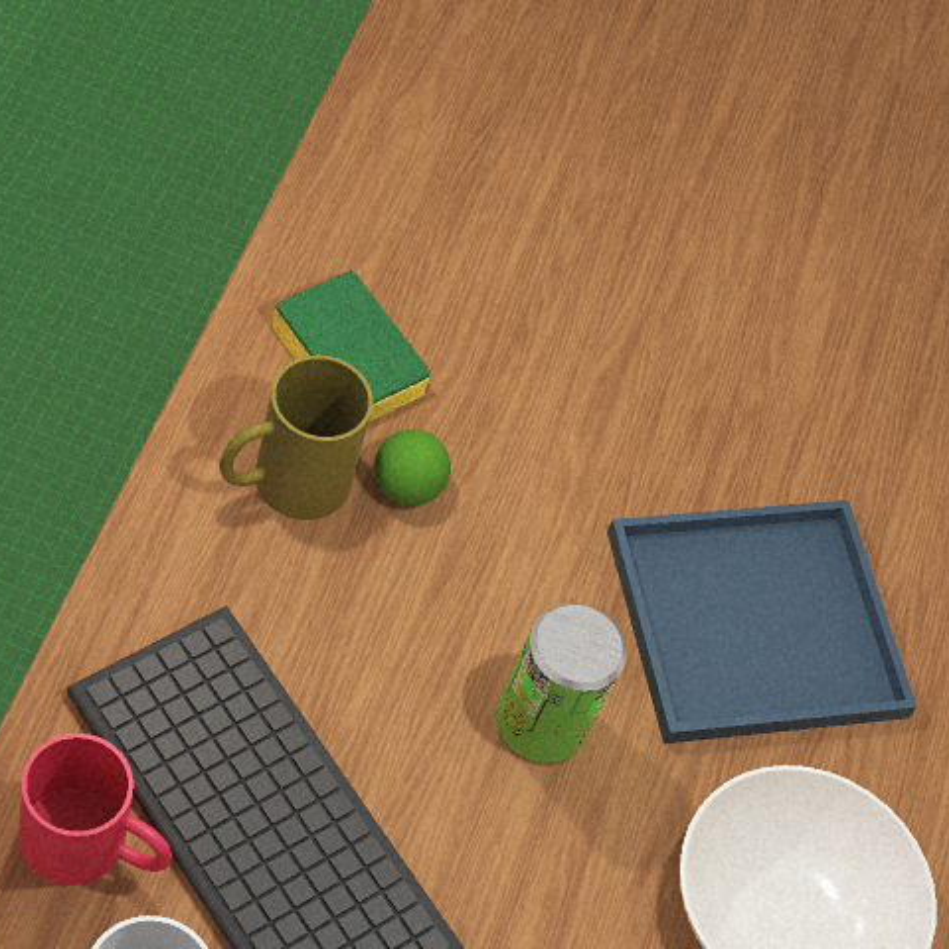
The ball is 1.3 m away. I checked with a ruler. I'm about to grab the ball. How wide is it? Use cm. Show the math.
Distance from the camera = 130.0 cm (given)
Endpoints: (374, 467), (449, 467)
Apparent size = 449 - 374 = 75 px
Focal length ≈ 2290 px
Real size = distance from the camera · apparent size / focal length = 130.0 · 75 / 2290 = 4.3 cm
